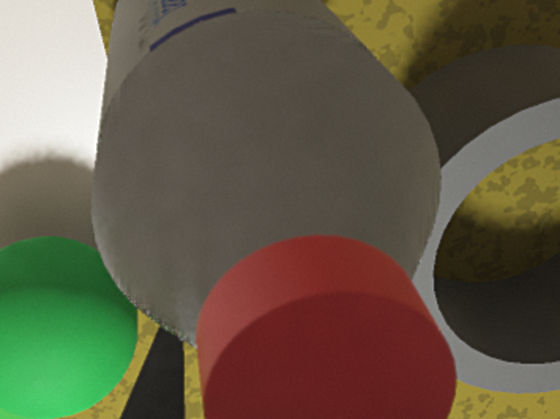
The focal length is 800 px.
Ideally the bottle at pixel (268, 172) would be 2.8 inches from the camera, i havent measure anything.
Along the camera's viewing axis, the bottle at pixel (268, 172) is 4.3 inches out.
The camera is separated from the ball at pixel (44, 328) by 8.5 inches.
